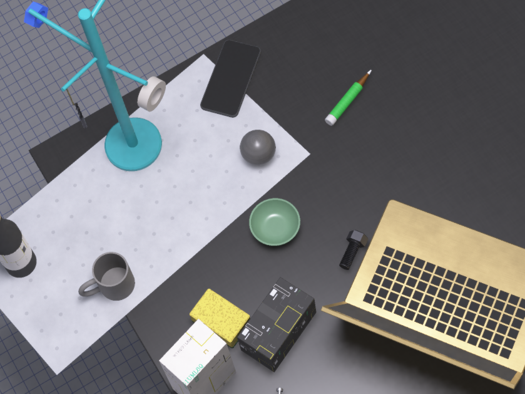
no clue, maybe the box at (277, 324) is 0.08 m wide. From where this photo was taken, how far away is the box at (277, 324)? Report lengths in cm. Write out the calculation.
Actual size ≈ 8.7 cm
Edges: (256, 310), (297, 338)
Size in the image = sqrt((297 - 256)^2 + (338 - 310)^2) = 50 px
Focal length ≈ 1400 px
Depth = focal length * actual size / size in the image = 1400 * 8.7 / 50 = 243.6 cm
